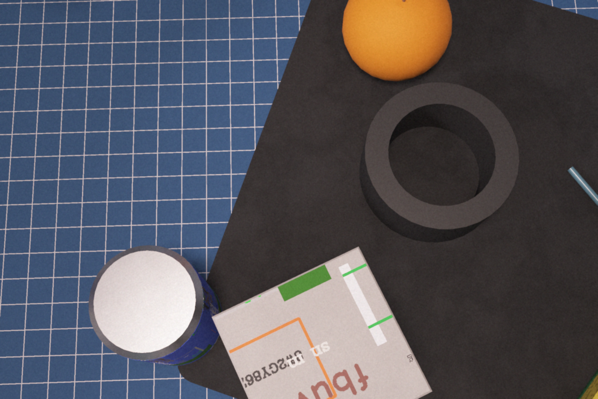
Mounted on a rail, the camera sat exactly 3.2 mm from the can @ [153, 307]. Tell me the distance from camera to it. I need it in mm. It looks closer to 414 mm, so I'd double-check that 3.2 mm.
